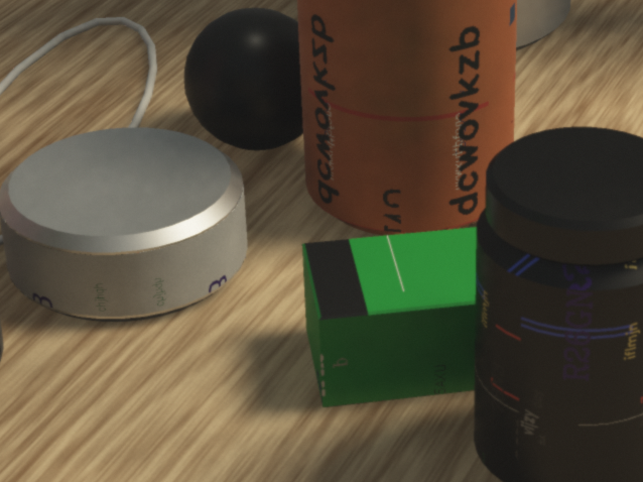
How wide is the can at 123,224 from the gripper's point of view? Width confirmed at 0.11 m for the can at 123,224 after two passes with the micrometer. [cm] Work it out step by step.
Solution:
Physical size ≈ 11.0 cm (from the question)
So the width is 11.0 cm.
